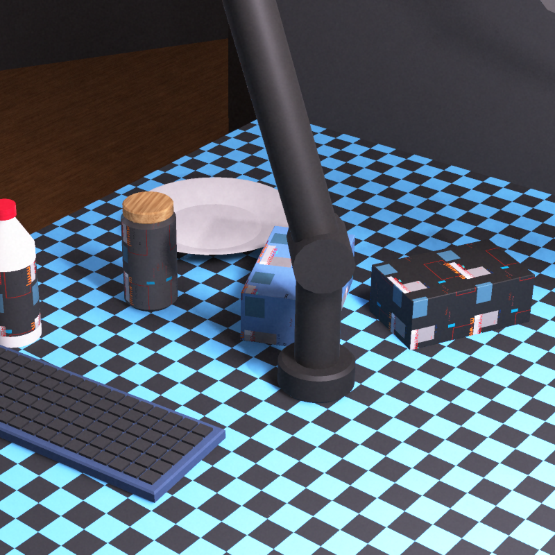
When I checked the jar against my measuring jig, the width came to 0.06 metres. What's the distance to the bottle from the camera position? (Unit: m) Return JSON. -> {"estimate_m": 1.49}
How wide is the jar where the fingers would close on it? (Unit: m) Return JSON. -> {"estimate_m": 0.06}
